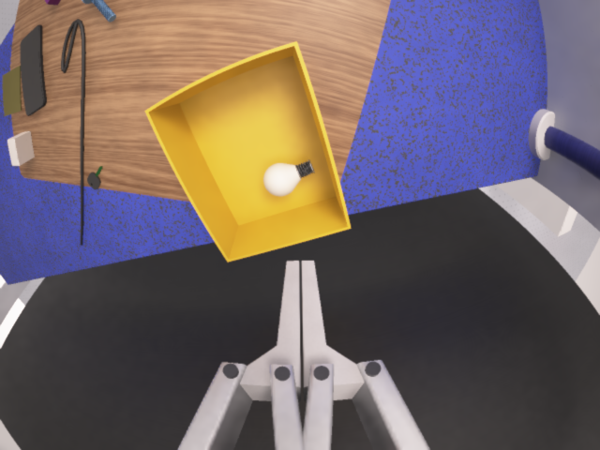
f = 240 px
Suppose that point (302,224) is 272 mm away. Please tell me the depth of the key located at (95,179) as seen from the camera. Along the camera's viewing axis, the key located at (95,179) is 261 mm out.
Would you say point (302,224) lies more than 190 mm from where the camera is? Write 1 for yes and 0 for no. 1
